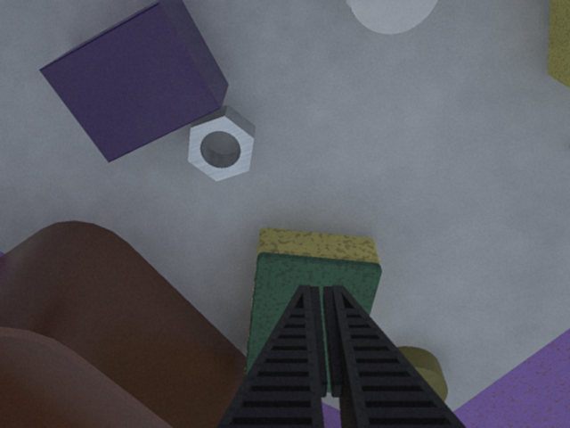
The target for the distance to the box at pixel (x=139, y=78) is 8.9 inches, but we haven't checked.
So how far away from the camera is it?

It's 8.3 inches away.

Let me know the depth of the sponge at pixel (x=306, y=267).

Its depth is about 10.6 inches.

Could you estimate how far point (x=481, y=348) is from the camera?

Around 13.7 inches.

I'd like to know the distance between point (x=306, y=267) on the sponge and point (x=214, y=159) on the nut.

About 3.1 inches.

